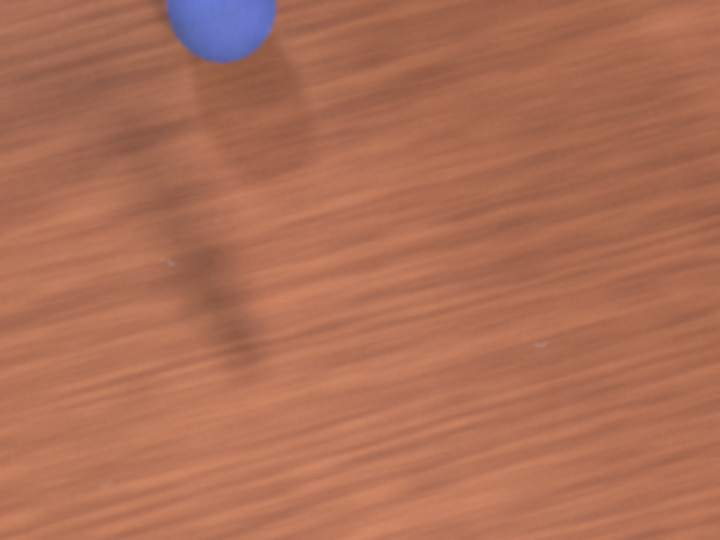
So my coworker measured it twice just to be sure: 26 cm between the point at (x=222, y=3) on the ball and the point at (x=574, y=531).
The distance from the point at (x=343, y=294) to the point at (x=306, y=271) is 1.9 cm.
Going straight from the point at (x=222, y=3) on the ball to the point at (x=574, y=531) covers 26 cm.
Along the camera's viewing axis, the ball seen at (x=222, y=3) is 25.9 cm out.
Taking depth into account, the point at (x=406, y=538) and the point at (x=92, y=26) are 25.4 cm apart.
